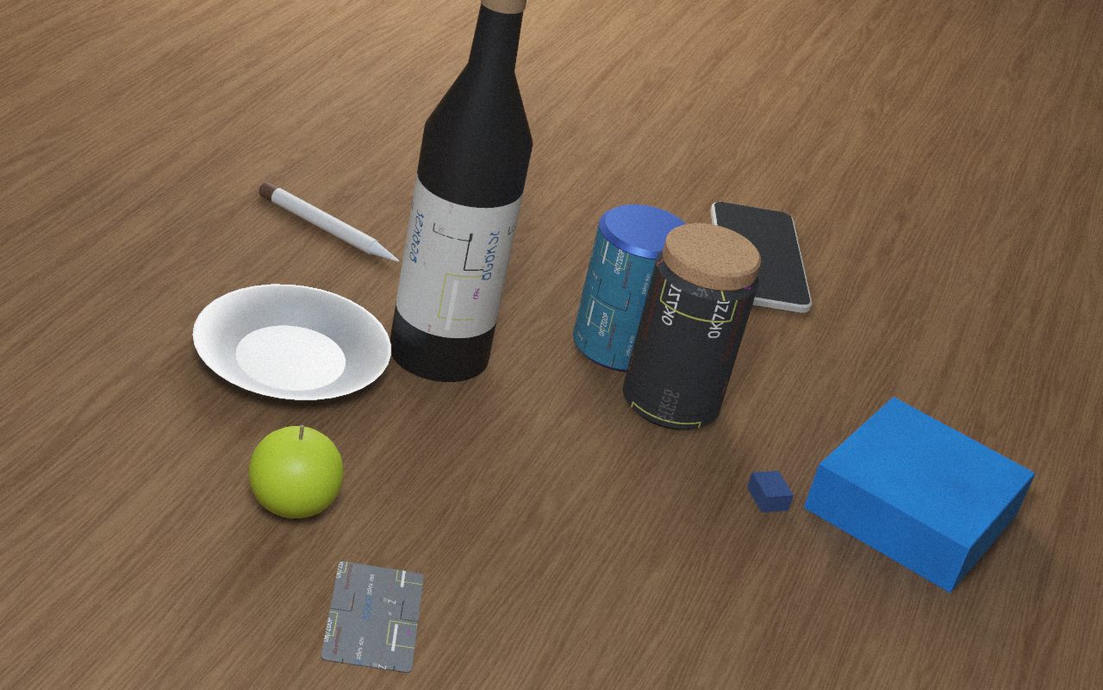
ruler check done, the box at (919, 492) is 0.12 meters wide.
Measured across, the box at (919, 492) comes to 0.12 meters.
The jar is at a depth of 1.137 meters.
